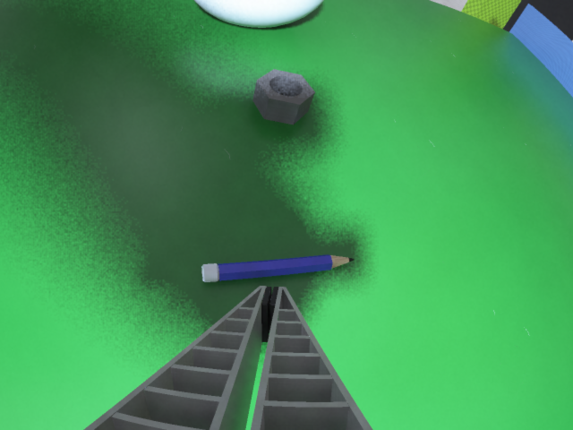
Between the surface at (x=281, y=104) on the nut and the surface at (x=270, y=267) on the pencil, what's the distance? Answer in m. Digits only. 0.118
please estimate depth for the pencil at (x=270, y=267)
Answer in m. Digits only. 0.168
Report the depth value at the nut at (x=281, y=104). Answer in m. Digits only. 0.222
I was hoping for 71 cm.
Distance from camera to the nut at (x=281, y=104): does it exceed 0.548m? No
